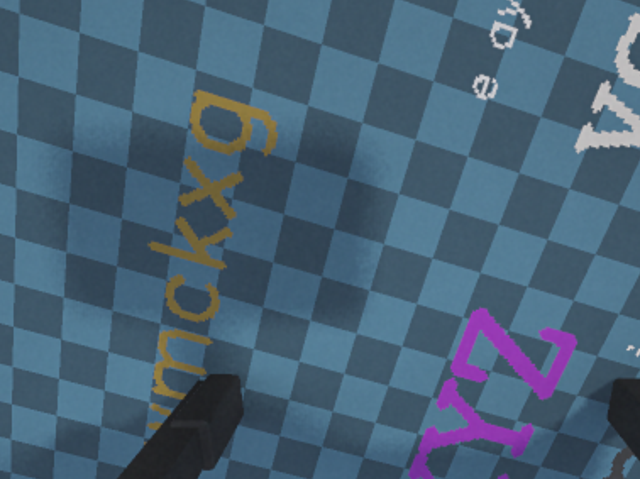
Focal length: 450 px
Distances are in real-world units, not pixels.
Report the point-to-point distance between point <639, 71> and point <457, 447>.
Roughly 11 centimetres.
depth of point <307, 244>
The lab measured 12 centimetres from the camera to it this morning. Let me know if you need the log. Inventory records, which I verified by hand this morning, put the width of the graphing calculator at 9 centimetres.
12 centimetres.
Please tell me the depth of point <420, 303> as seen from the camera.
Roughly 12 centimetres.
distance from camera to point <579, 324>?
Roughly 11 centimetres.
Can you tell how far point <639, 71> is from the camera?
Roughly 10 centimetres.
